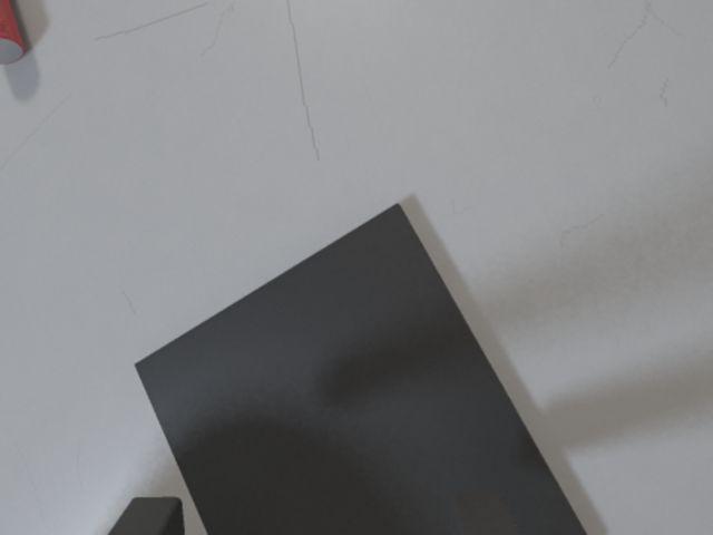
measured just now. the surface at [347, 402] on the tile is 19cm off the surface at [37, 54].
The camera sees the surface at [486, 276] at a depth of 14.7cm.
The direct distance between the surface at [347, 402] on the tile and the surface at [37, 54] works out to 19cm.
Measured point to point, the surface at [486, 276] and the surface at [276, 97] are 9.4cm apart.
